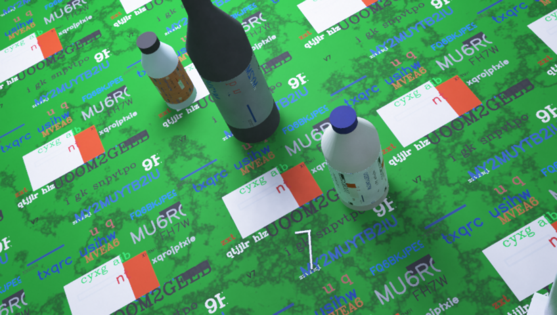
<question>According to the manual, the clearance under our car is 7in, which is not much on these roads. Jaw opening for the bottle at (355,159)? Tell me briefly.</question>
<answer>Around 2.6in across.</answer>
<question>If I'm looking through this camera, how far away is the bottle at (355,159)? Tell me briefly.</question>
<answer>Maybe 30.1in.</answer>
